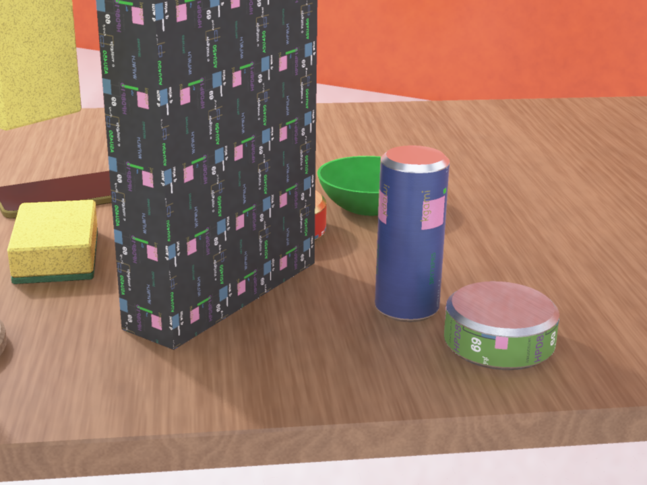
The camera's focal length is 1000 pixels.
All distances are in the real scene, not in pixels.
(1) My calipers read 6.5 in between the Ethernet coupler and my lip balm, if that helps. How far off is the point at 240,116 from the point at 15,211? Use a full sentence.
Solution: Measured in 3D, the distance from the point at 15,211 to the point at 240,116 is 13.2 in.
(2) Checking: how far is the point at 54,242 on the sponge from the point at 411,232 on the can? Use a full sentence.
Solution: A string stretched from the point at 54,242 on the sponge to the point at 411,232 on the can would measure 12.2 in.
